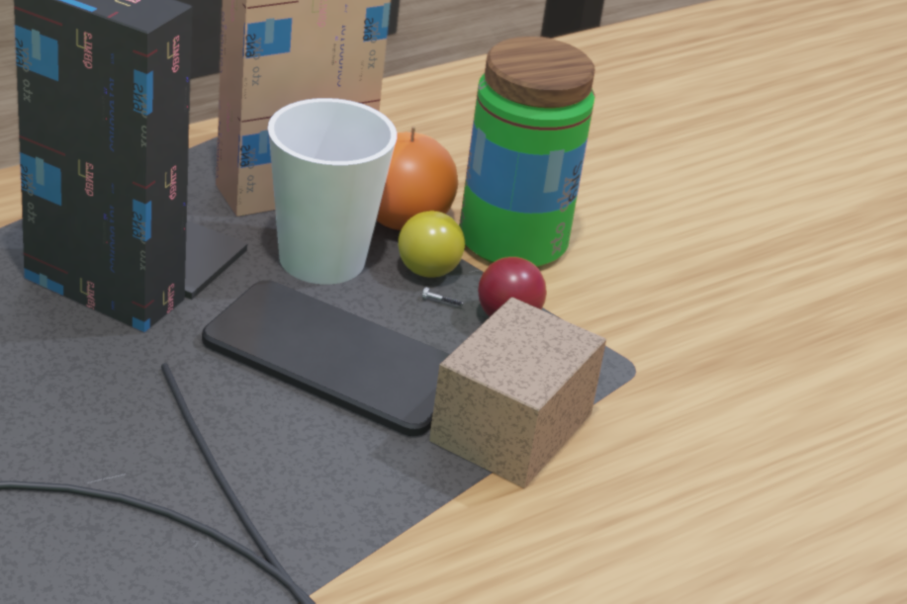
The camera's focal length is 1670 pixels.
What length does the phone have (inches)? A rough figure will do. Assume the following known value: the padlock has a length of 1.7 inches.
5 inches.
